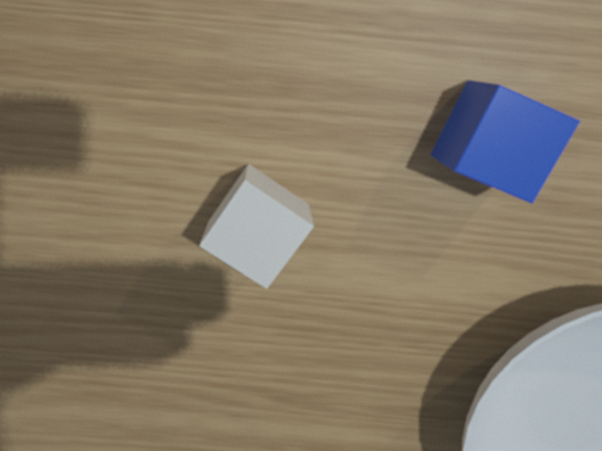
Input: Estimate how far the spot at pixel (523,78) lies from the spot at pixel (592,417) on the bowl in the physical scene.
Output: Estimated: 22.8 cm.
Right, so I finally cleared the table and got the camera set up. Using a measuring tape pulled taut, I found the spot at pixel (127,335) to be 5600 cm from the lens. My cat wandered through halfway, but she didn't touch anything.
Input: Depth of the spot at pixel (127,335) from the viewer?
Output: It looks closer to 34.2 cm, so I'd double-check that 5600 cm.
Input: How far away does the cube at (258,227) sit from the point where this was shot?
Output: It's 28 cm away.
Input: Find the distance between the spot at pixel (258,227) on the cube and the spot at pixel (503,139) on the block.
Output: Approximately 12.6 cm.
